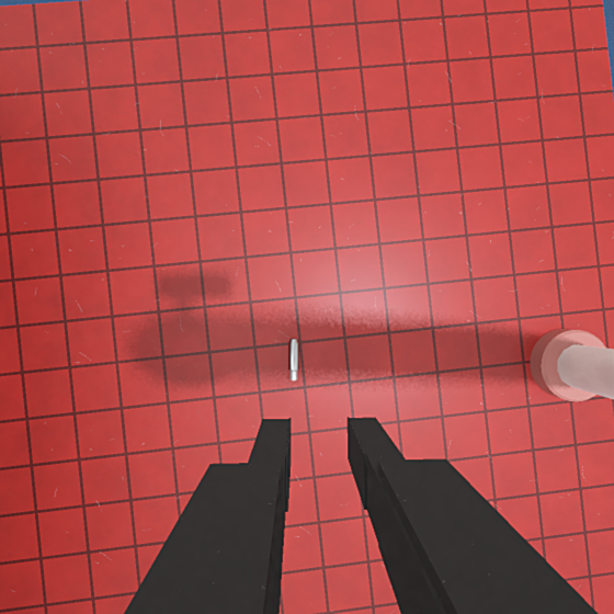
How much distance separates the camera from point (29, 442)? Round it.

~35 cm

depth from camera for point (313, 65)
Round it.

~36 cm

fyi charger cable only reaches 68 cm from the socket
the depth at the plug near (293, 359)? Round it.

~34 cm

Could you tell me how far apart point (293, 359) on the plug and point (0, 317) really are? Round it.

~37 cm

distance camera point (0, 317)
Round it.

~35 cm

